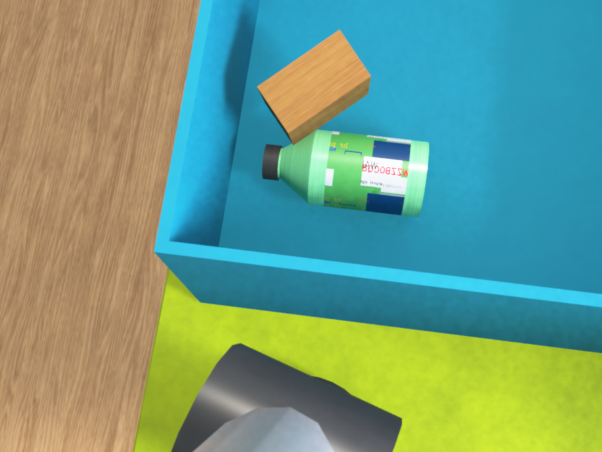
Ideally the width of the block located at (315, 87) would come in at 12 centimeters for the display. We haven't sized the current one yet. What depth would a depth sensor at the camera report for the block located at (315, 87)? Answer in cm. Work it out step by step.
Real size: about 7.8 cm
Opposite edges: (274, 116), (359, 58)
Size in pixels = sqrt((359 - 274)^2 + (116 - 58)^2) = 103 px
Focal length: about 750 px
Depth = focal length * real size / size in pixels = 750 * 7.8 / 103 = 56.8 cm
